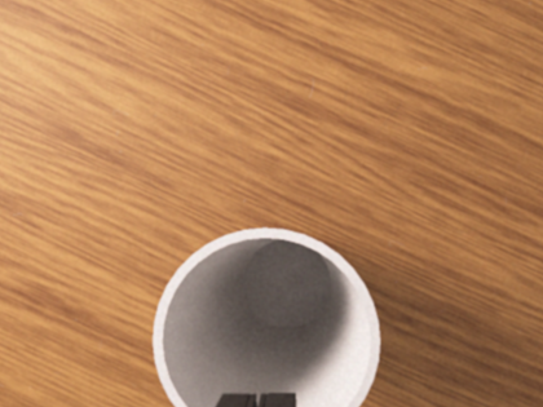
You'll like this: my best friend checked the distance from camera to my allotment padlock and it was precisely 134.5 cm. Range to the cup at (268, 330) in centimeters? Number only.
25.6
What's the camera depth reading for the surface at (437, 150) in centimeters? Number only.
25.6
